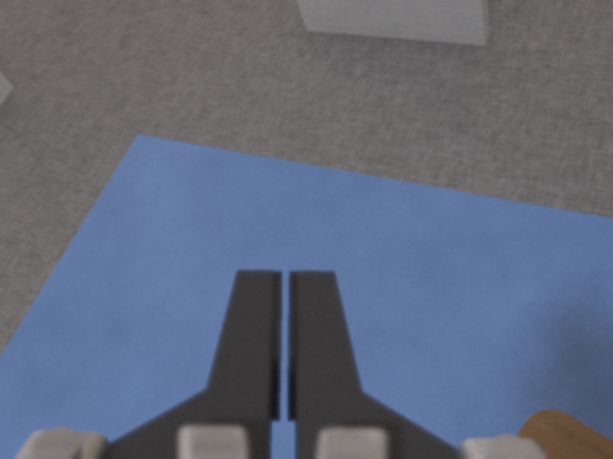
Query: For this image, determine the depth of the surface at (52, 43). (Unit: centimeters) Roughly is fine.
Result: 230 cm
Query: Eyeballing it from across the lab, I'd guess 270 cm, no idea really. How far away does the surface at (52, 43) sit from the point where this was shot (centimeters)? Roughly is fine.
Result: 230 cm
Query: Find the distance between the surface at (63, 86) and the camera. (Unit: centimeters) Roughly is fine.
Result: 216 cm
